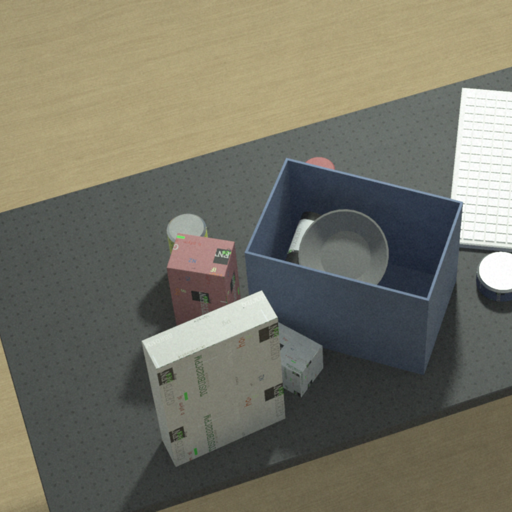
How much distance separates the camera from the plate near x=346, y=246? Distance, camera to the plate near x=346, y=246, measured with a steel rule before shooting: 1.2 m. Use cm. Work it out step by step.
Depth ≈ 120.0 cm (as stated)
No estimate is needed, so the answer is 120.0 cm.
